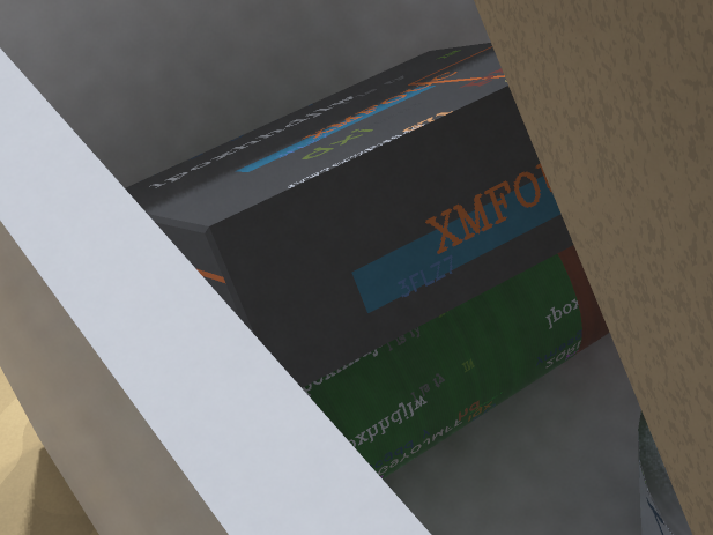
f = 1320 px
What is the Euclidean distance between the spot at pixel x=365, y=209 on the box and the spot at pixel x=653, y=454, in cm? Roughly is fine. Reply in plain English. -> The spot at pixel x=365, y=209 on the box and the spot at pixel x=653, y=454 are 9 centimetres apart.
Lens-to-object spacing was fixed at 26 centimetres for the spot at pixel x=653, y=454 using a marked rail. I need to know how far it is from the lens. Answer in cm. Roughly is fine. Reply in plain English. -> Measured from the camera, the spot at pixel x=653, y=454 is 26 centimetres away.
